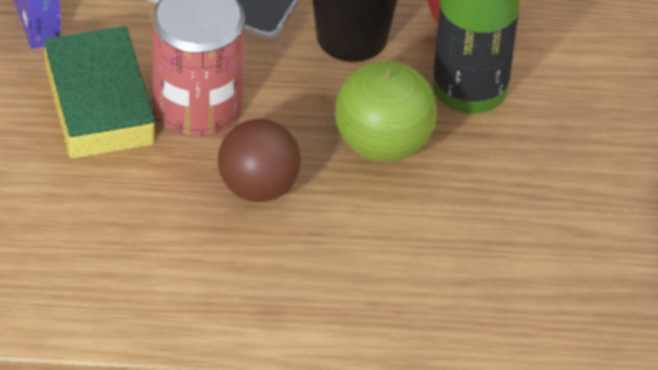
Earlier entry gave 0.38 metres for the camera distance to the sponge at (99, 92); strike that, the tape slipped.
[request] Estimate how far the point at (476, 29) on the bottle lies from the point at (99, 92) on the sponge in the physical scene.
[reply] 0.31 metres
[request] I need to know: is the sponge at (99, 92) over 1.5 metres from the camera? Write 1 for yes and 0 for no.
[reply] 1
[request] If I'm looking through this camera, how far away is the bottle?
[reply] 2.22 metres
